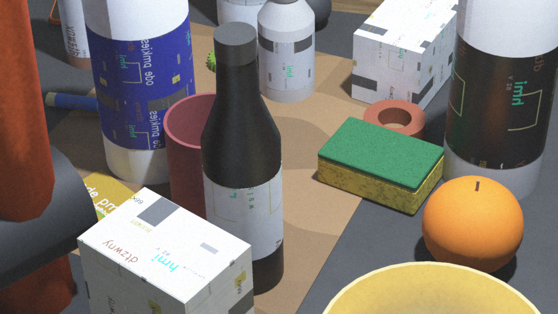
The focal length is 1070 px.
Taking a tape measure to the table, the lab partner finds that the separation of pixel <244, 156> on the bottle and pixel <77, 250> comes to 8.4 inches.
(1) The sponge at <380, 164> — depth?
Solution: 36.8 inches
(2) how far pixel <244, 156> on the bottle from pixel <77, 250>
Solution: 8.4 inches
